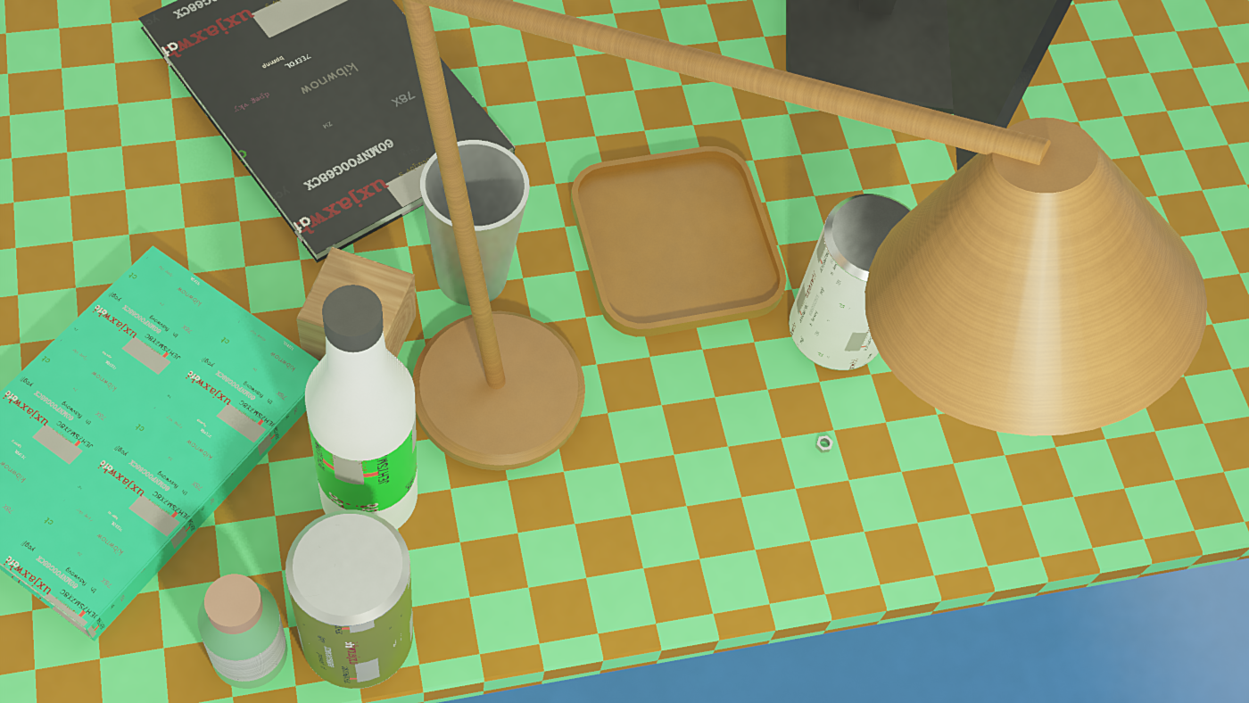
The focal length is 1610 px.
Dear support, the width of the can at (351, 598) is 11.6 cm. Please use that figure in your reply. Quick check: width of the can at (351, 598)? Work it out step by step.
Real span ≈ 11.6 cm (from the question)
Answer: 11.6 cm
